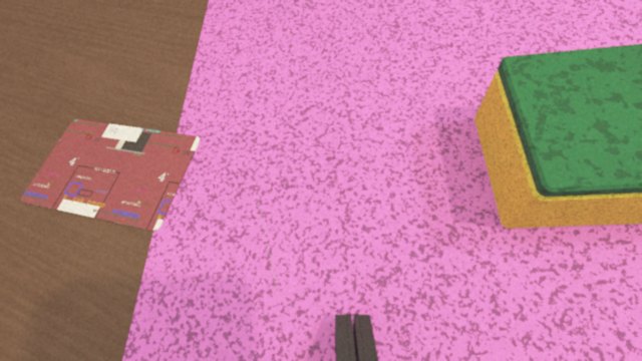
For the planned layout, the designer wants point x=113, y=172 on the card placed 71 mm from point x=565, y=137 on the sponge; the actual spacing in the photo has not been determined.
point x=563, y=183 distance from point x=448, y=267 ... 51 mm
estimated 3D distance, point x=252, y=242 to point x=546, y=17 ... 201 mm
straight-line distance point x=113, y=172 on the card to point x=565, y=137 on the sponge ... 201 mm
